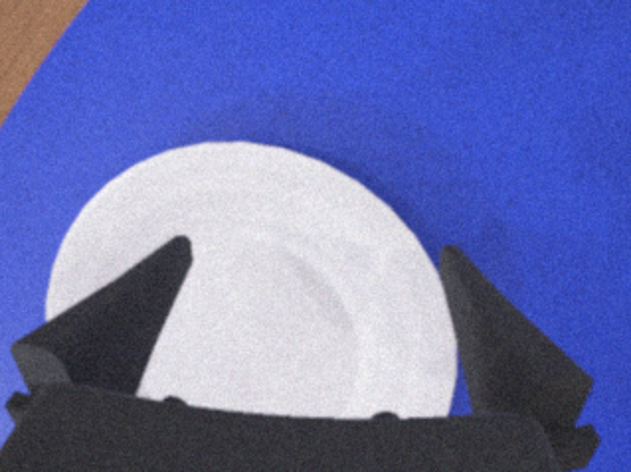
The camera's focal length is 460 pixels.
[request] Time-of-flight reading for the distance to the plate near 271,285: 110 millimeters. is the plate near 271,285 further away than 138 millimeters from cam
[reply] No.
